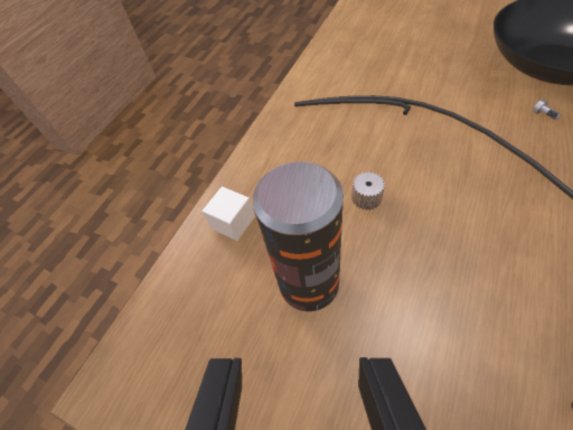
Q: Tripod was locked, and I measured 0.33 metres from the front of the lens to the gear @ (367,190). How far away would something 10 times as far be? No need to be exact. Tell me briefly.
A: That comes to 3.3 metres.
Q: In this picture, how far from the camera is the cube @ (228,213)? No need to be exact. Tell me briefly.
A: The depth is 0.32 metres.
